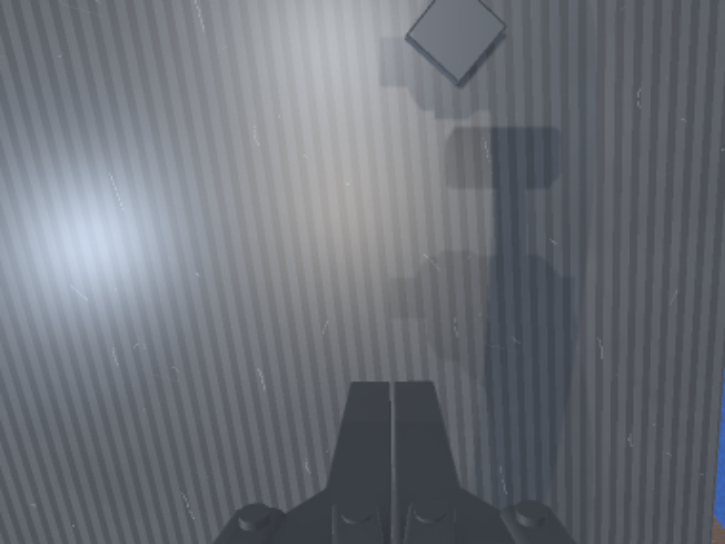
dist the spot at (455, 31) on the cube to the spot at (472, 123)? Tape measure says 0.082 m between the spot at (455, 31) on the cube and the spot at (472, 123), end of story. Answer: 0.082 m
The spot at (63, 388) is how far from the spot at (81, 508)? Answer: 0.126 m
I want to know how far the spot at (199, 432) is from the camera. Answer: 0.594 m
